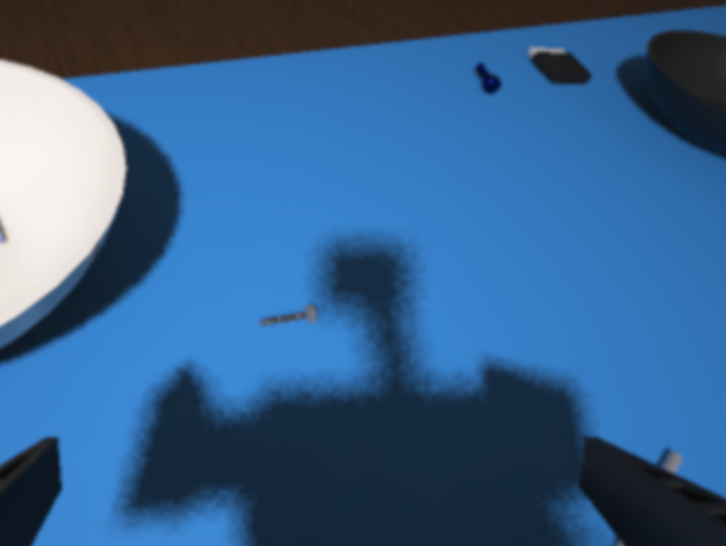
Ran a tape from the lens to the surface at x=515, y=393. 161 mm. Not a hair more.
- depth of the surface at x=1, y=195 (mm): 153
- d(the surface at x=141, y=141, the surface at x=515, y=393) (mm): 163
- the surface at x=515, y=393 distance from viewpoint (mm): 161
